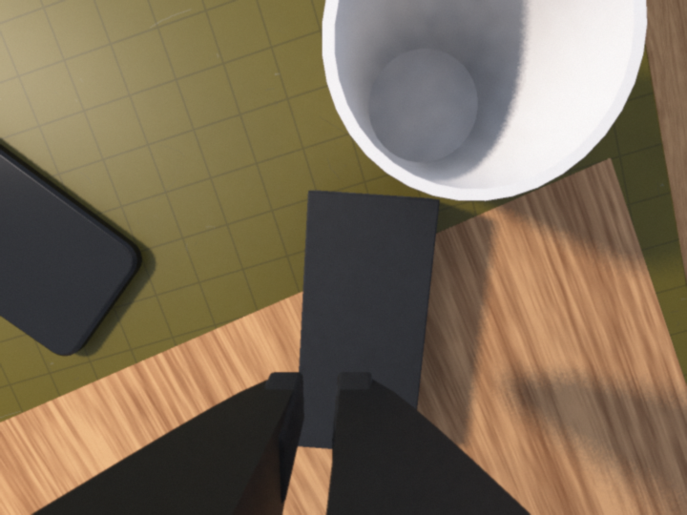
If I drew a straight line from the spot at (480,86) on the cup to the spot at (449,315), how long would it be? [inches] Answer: 4.2
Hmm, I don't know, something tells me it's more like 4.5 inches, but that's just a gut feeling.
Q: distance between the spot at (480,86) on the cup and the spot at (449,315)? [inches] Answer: 4.2
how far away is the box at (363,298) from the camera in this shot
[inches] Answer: 6.8
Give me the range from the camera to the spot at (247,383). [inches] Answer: 8.4
